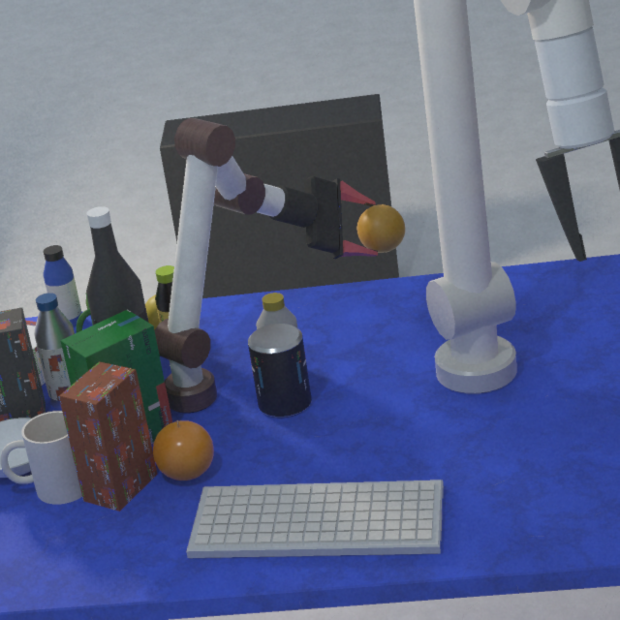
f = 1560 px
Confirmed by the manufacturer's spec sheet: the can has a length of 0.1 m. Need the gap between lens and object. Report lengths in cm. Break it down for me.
Real span = 10.0 cm (given)
Opposite edges: (272, 325), (288, 416)
Span in the image = √((288 - 272)² + (416 - 325)²) = 92 px
Distance from the camera = focal length × real span / span in the image = 1560 × 10.0 / 92 = 169.6 cm
